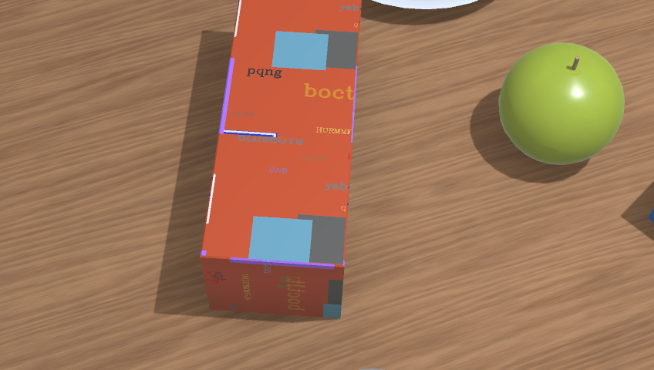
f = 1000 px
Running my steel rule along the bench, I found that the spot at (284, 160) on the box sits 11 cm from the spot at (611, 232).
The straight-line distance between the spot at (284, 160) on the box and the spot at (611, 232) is 11 cm.
